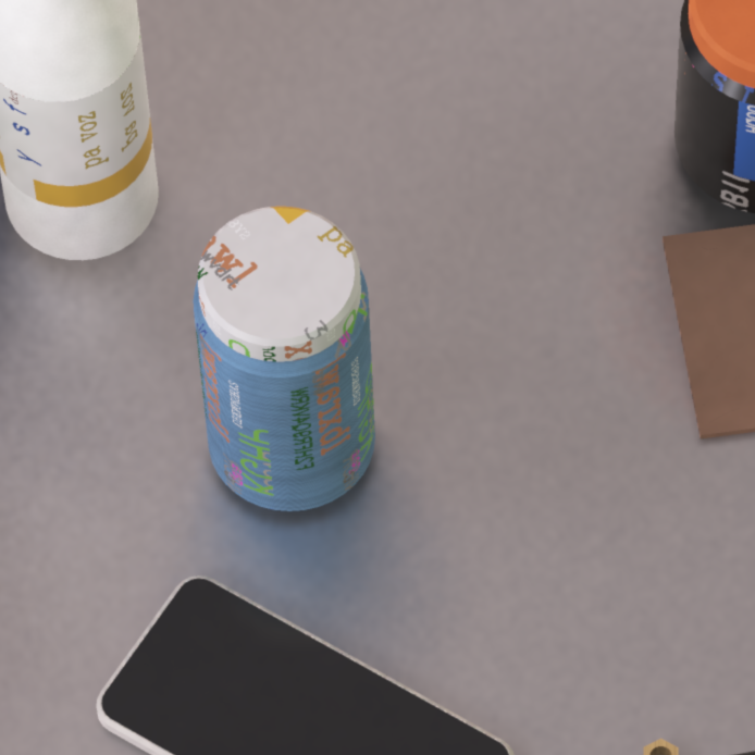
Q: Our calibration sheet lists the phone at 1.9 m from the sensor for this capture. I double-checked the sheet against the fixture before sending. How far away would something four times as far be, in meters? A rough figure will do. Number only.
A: 7.6
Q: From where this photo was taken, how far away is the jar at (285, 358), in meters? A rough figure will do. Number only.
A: 1.8
